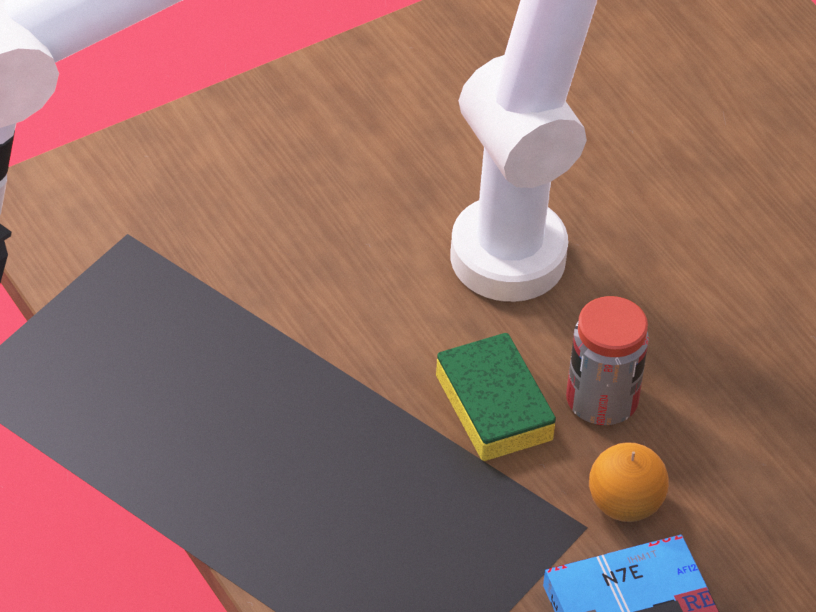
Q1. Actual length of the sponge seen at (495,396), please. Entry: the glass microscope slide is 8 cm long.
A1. 11 cm

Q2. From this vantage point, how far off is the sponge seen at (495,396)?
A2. 276 cm

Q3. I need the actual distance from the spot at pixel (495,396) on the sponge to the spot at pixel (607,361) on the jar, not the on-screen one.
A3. 11 cm

